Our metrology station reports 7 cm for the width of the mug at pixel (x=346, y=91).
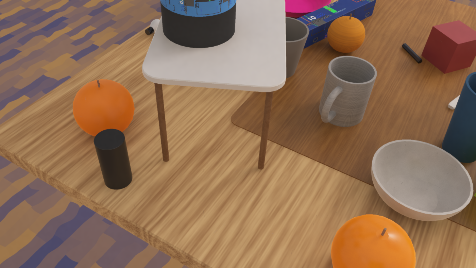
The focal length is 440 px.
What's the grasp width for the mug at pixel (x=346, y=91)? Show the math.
Real span = 7.0 cm (as stated)
No estimate is needed, so the answer is 7.0 cm.
